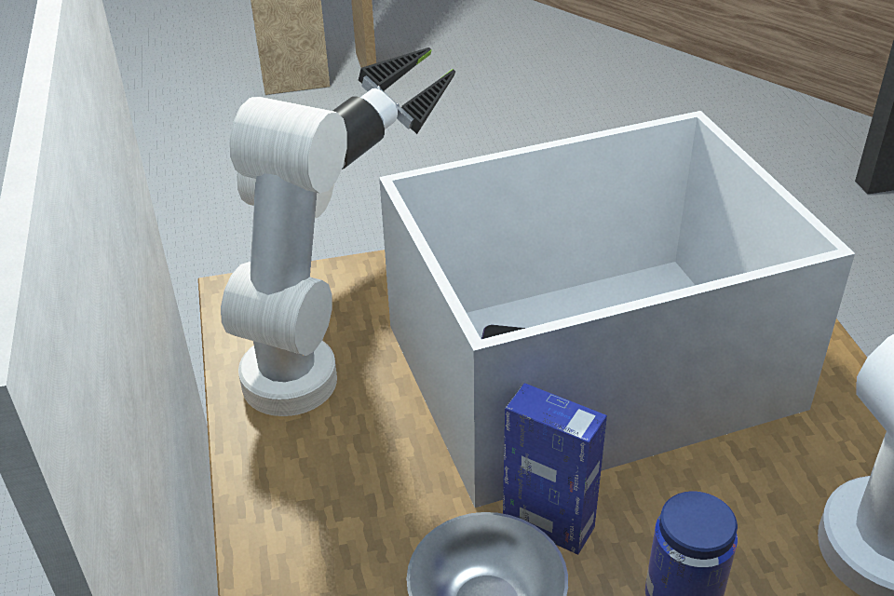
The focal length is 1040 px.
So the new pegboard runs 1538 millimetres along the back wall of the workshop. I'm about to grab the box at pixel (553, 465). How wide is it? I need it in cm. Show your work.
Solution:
Depth ≈ 98.3 cm
Edge pixels: (504, 463), (600, 474)
Size in pixels = √((600 - 504)² + (474 - 463)²) = 97 px
True size = depth × size in pixels / focal length = 98.3 × 97 / 1040 = 9.2 cm
